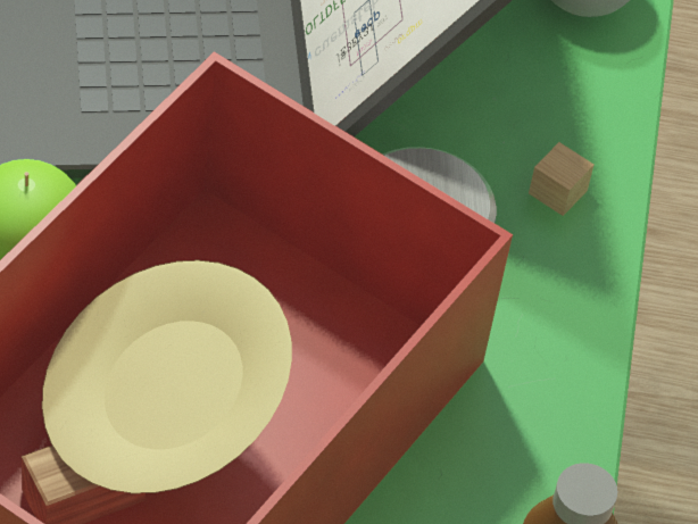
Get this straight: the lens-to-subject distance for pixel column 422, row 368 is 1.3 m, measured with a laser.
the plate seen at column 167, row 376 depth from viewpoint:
1.3 m.
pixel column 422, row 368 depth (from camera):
1.3 m.
